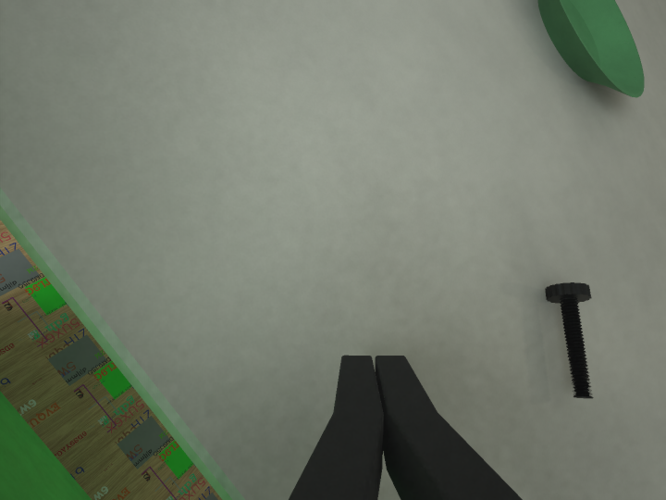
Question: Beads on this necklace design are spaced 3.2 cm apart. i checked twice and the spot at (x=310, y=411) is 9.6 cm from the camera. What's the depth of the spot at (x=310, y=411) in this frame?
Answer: 9.6 cm

